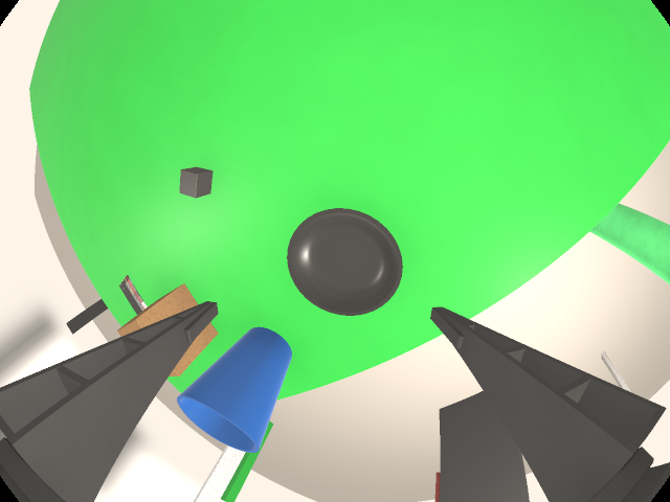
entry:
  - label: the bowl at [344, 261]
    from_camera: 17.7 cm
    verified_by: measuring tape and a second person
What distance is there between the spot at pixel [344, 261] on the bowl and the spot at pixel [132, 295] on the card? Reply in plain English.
It comes to 33 cm.

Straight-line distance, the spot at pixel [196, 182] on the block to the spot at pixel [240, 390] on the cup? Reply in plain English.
It comes to 15.7 cm.

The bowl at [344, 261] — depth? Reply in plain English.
You said it's 17.7 cm.

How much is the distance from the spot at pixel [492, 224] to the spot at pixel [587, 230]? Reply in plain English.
Straight line: 9.2 cm.

